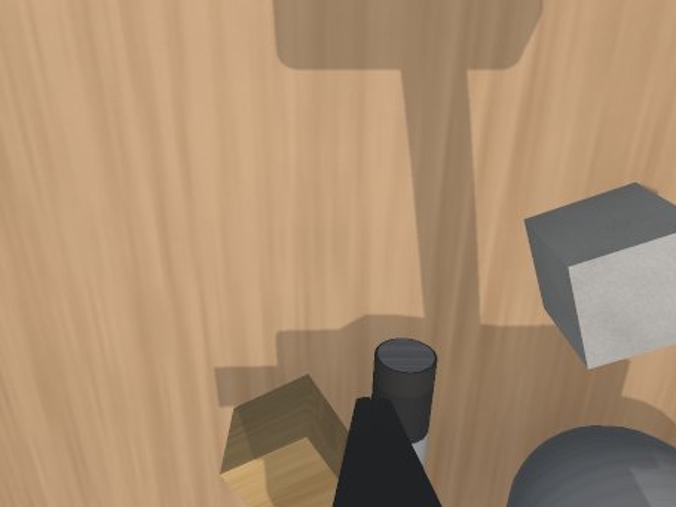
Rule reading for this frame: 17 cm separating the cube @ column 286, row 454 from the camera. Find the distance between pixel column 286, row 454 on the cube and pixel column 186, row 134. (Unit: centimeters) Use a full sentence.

The direct distance between pixel column 286, row 454 on the cube and pixel column 186, row 134 works out to 10.1 cm.

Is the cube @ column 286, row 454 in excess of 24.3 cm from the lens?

no

